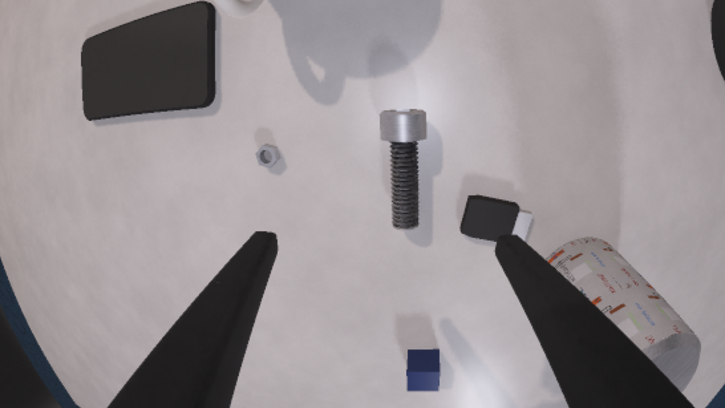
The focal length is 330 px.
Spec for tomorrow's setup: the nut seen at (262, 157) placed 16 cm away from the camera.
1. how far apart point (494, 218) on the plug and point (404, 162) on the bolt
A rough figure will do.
6 cm
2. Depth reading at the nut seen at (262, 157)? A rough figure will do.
20 cm
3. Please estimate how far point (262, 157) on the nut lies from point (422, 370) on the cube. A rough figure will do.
18 cm
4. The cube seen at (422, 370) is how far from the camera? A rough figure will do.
21 cm
